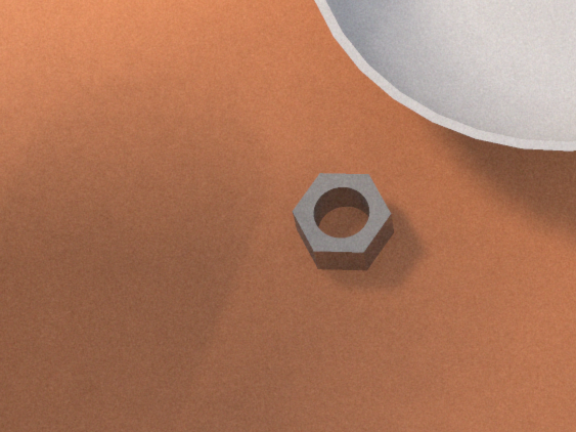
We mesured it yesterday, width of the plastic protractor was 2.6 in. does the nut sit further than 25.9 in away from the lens Yes.
